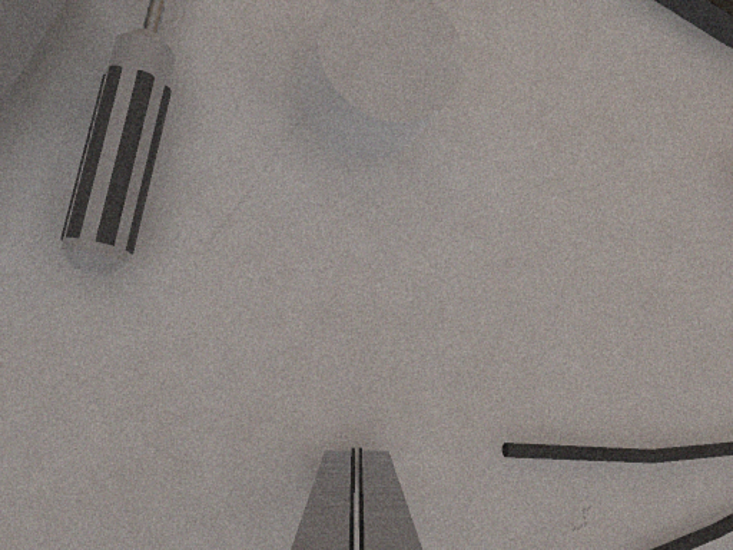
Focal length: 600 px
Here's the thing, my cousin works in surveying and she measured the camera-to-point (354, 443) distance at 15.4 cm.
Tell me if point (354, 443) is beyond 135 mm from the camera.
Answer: yep
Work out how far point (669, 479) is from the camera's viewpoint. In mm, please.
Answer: approx. 176 mm
